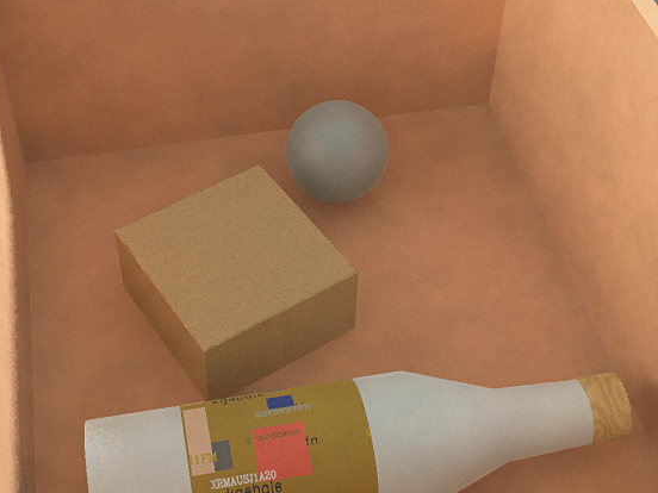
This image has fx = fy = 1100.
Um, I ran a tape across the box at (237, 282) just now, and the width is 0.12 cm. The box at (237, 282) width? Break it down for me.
0.12 cm can't be right, so I'll go by the picture.
Distance from the camera ≈ 54.4 cm
Endpoints: (151, 324), (321, 232)
Size in the image = √((321 - 151)² + (324 - 232)²) = 193 px
Physical size = distance from the camera · size in the image / focal length = 54.4 · 193 / 1100 = 9.5 cm
